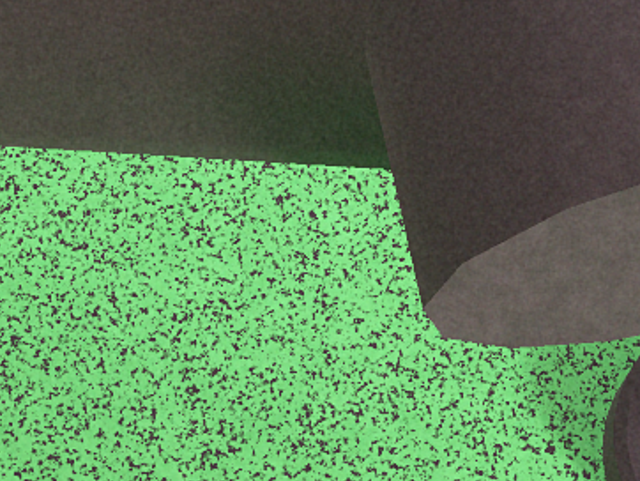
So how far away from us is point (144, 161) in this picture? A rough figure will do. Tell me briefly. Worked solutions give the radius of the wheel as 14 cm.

Somewhere near 68 cm.

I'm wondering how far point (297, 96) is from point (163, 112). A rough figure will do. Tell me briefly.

Estimated: 3 cm.

